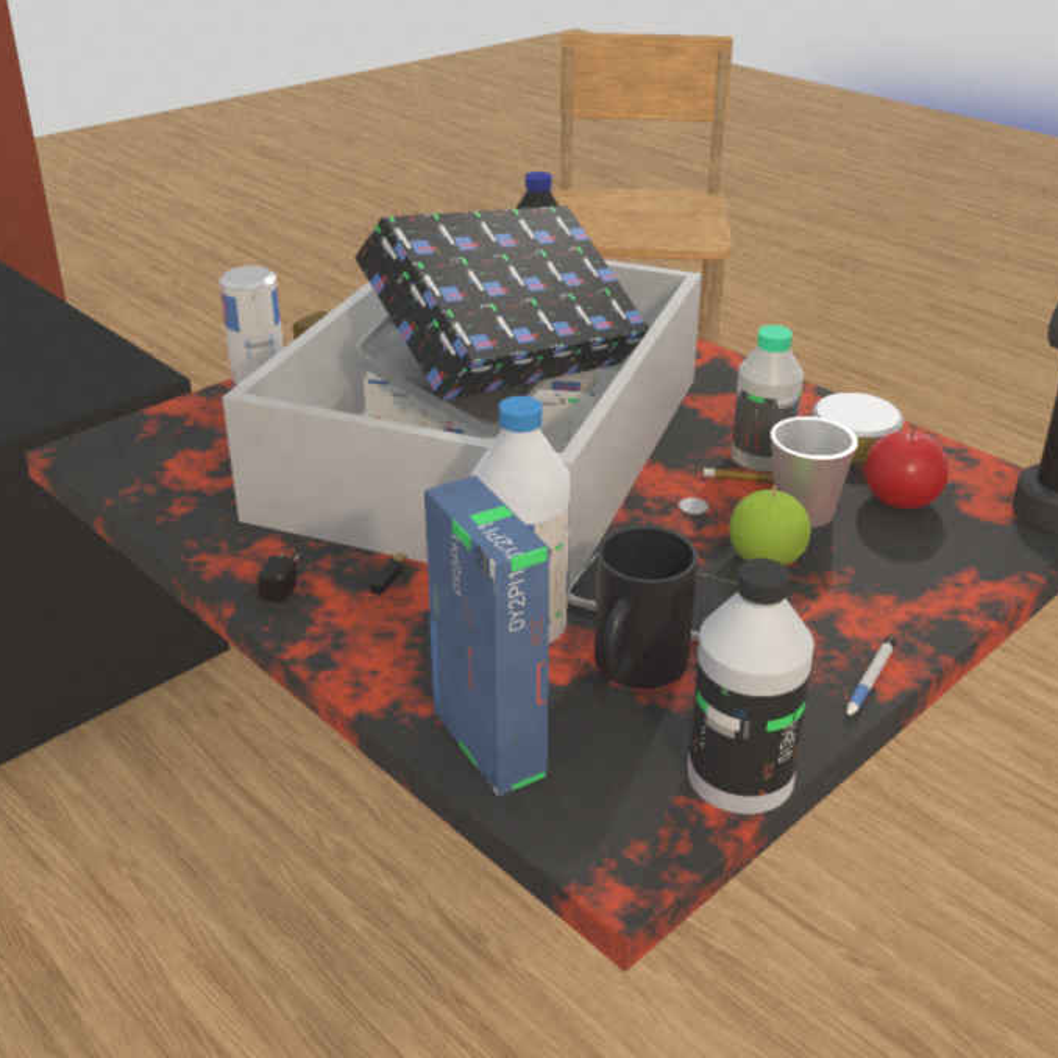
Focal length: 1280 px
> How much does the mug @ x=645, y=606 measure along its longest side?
Approximately 115 millimetres.
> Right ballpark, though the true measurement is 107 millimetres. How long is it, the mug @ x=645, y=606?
107 millimetres, as you mentioned.
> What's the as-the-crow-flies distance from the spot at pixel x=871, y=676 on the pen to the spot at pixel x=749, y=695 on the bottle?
Straight line: 176 millimetres.
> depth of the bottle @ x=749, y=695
The camera is 710 millimetres from the bottle @ x=749, y=695.
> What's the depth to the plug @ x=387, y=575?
That's 942 millimetres.
